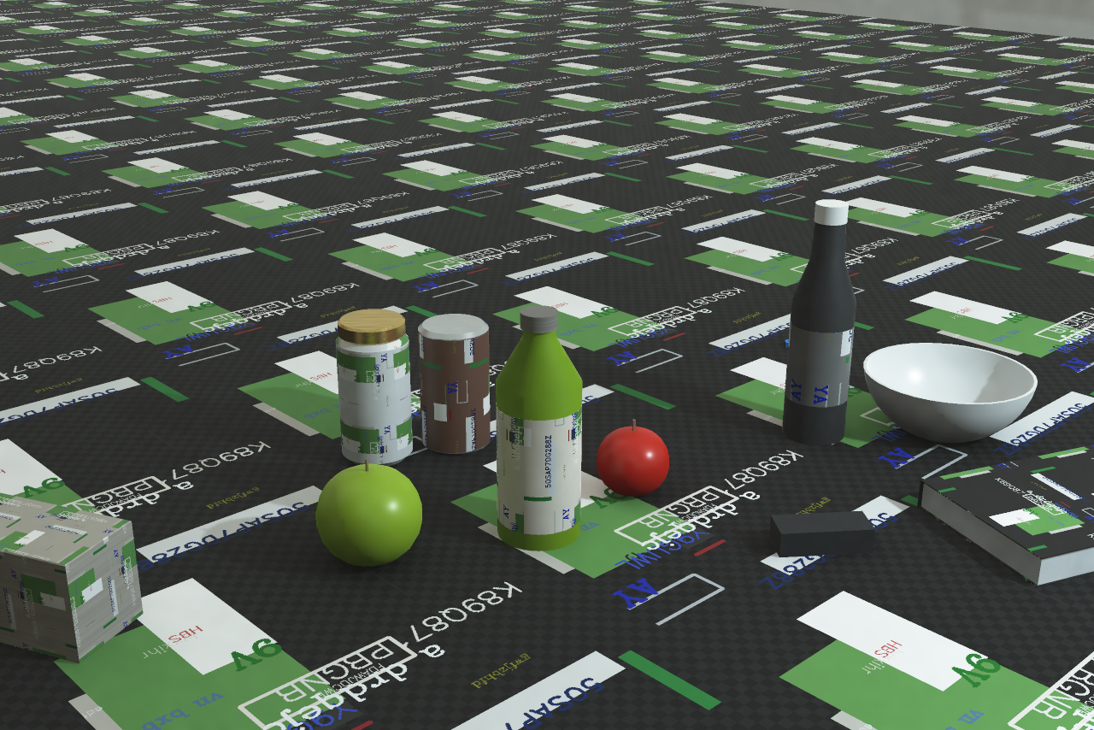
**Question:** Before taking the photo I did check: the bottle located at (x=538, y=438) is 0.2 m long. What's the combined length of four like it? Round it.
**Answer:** 0.8 m

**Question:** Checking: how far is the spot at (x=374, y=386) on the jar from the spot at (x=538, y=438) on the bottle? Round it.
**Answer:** 0.21 m

